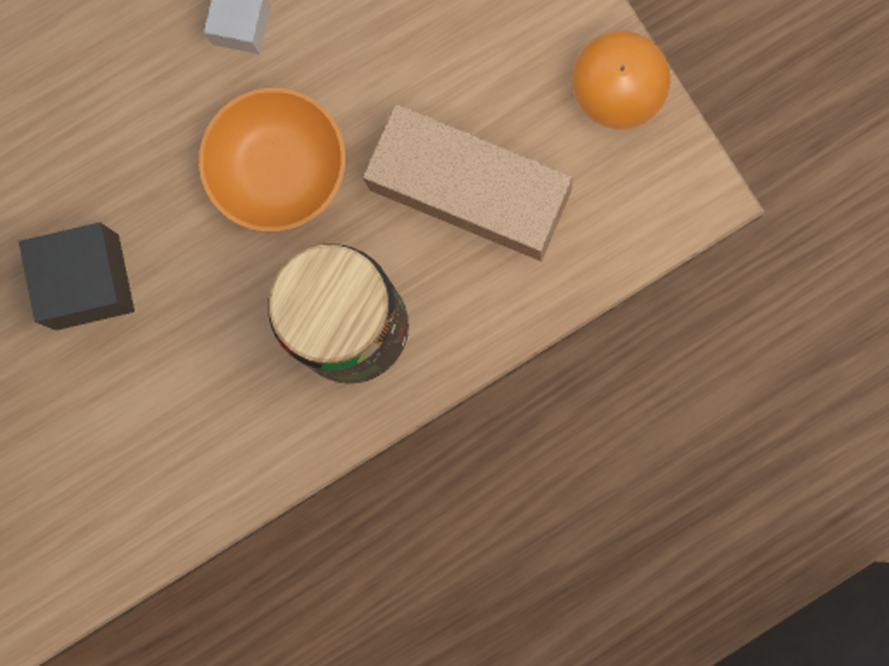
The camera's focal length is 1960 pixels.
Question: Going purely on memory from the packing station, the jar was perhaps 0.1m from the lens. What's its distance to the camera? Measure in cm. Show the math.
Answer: True size ≈ 7.6 cm
Edges: (296, 357), (383, 271)
Apparent size = √((383 - 296)² + (357 - 271)²) = 122 px
Distance = focal length · true size / apparent size = 1960 · 7.6 / 122 = 122.1 cm
